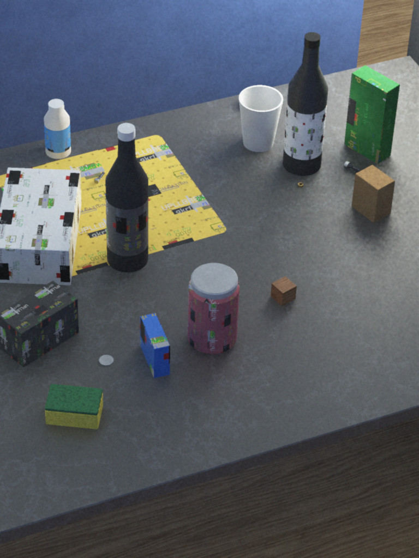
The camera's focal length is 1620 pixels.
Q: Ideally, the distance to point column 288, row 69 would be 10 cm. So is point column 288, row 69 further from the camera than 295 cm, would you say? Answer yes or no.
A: Yes.
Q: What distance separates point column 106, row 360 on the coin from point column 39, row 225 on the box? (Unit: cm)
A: 30 cm.
